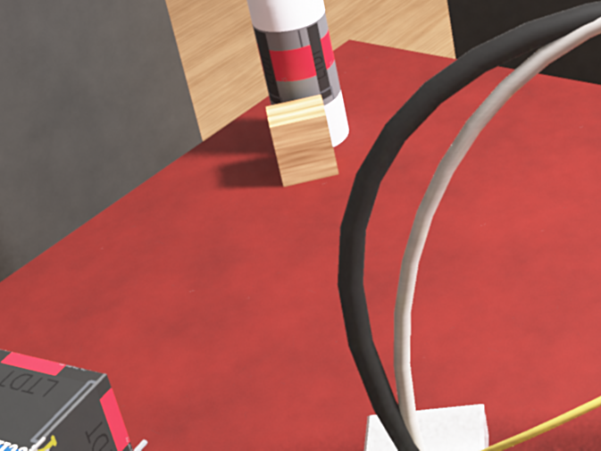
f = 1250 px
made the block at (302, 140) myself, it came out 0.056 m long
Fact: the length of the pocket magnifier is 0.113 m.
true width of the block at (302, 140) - 0.039 m
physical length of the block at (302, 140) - 0.056 m
